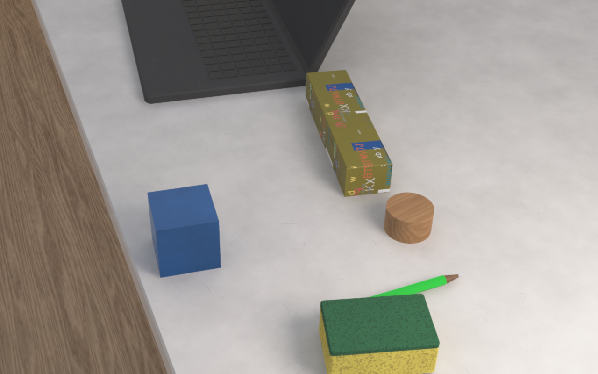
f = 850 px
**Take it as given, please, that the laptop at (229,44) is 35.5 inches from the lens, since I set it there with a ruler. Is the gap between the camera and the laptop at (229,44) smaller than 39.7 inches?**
yes

